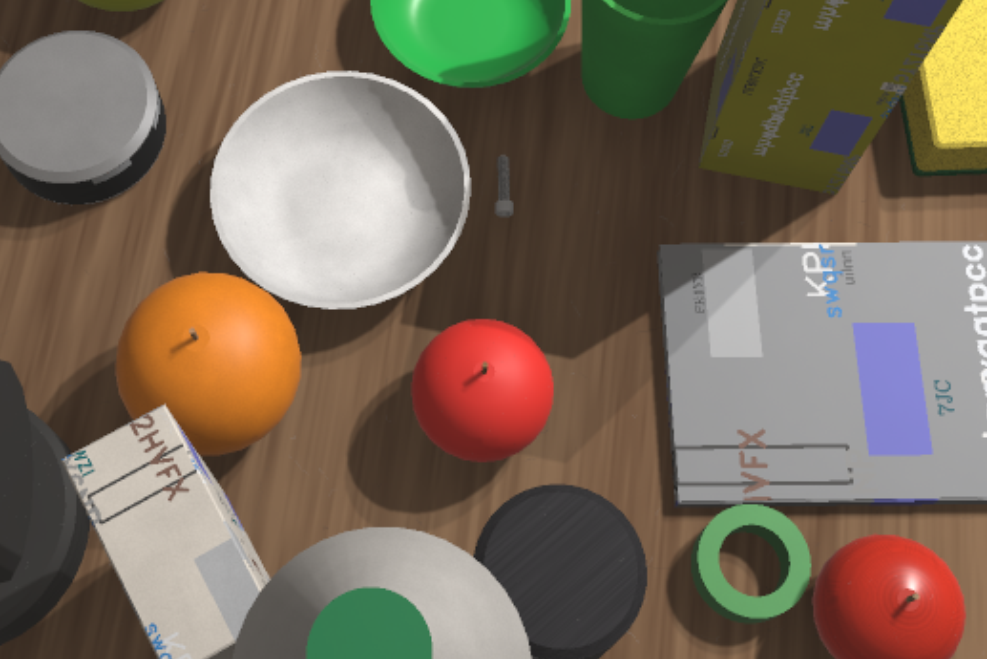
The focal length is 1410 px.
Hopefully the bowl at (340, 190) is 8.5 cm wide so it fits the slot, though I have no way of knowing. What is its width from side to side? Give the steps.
Distance ≈ 68.6 cm
Endpoints: (210, 190), (470, 190)
Span in the image = 470 - 210 = 260 px
Physical span = distance · span in the image / focal length = 68.6 · 260 / 1410 = 12.6 cm
